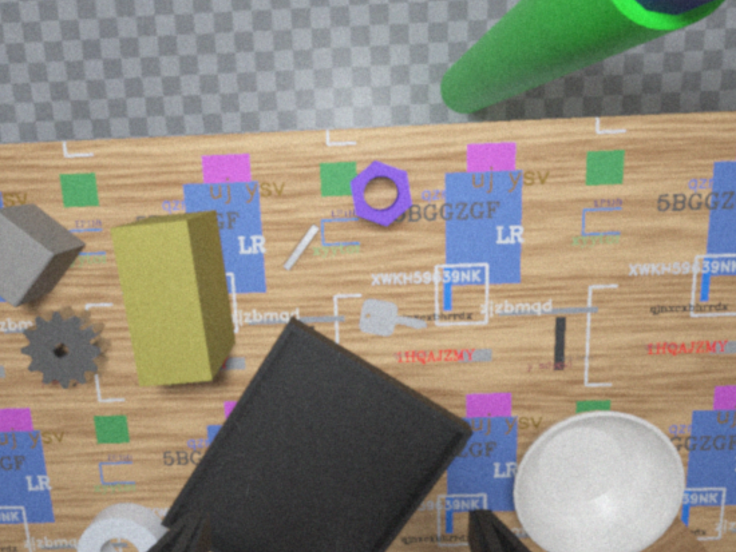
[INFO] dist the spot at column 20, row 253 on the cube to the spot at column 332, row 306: 21.1cm
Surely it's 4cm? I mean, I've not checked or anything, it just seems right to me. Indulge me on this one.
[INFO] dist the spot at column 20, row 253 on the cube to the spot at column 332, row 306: 21.1cm
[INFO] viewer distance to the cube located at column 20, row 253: 34.7cm
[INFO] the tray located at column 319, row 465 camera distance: 43.1cm
